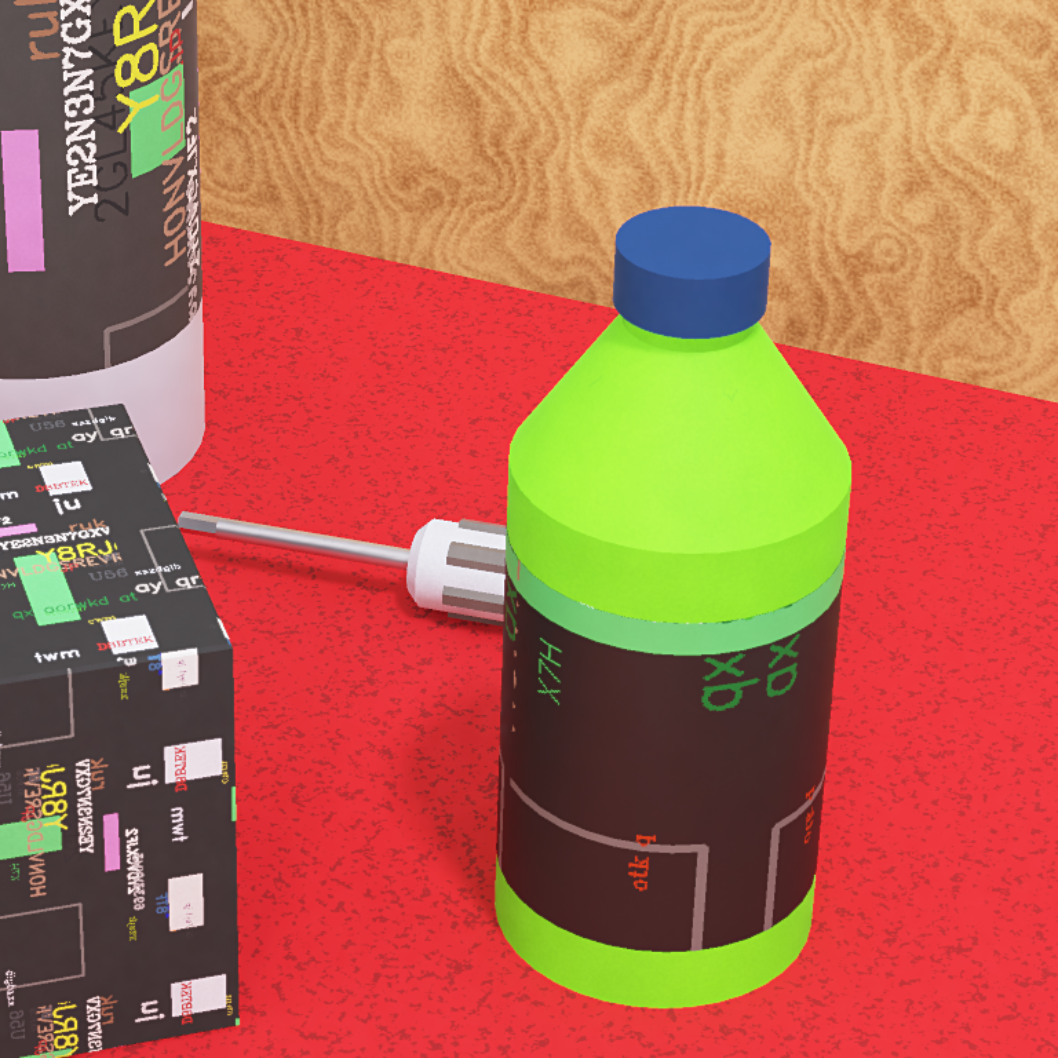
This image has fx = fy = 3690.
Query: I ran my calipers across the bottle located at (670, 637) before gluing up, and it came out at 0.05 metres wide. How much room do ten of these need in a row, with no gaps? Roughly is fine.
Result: 0.5 metres
